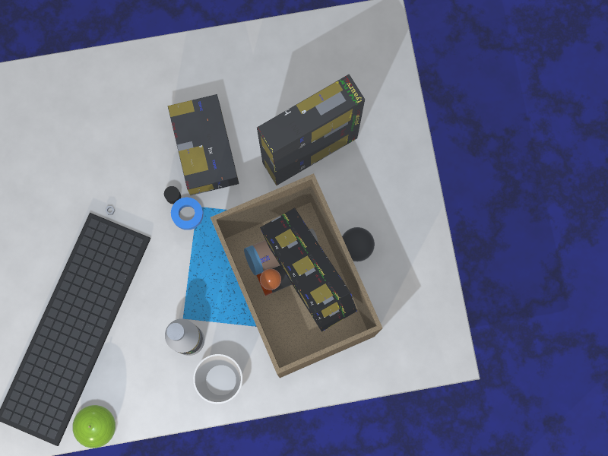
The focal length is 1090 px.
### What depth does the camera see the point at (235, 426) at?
~2.74 m

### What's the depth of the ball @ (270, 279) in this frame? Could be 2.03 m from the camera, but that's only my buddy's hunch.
~2.01 m

